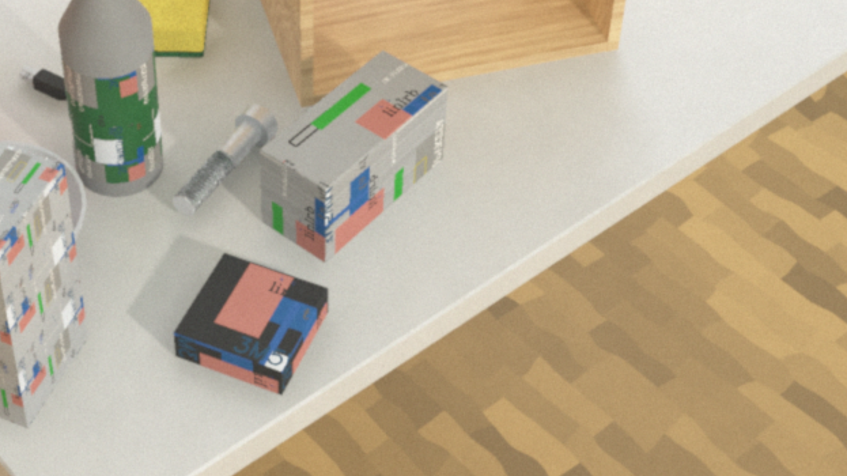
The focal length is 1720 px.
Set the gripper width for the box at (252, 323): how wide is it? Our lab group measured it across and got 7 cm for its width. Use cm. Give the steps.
True size = 7.0 cm (as stated)
No estimate is needed, so the answer is 7.0 cm.
